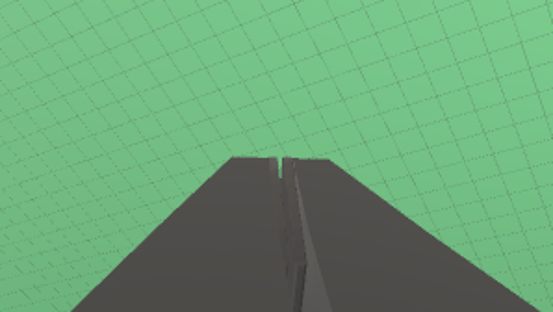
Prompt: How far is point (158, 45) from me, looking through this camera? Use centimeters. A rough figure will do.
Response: Approx. 38 cm

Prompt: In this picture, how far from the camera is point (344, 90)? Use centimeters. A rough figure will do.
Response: Approx. 38 cm

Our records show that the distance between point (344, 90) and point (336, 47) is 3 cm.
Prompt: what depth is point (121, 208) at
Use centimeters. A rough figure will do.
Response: Approx. 51 cm

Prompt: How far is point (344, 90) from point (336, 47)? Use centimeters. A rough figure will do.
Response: 3 cm

